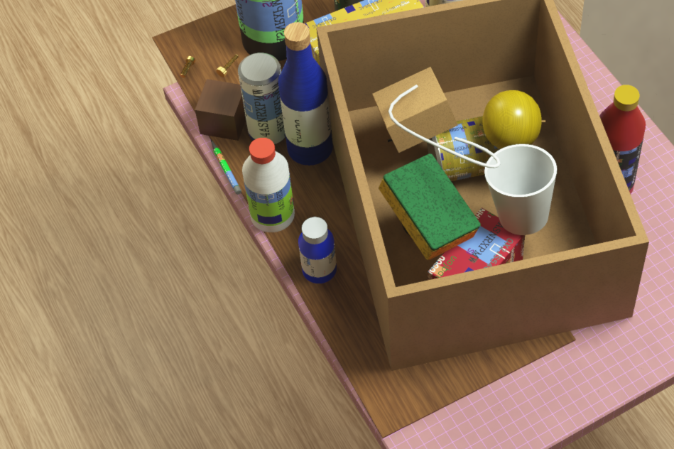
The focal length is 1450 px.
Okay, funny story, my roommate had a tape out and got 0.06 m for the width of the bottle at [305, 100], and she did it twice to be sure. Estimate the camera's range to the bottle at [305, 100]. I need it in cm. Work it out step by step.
Physical size = 6.0 cm (your figure)
Edges: (280, 96), (327, 91)
Size in the image = √((327 - 280)² + (96 - 91)²) = 47 px
Distance = focal length · physical size / size in the image = 1450 · 6.0 / 47 = 185.1 cm
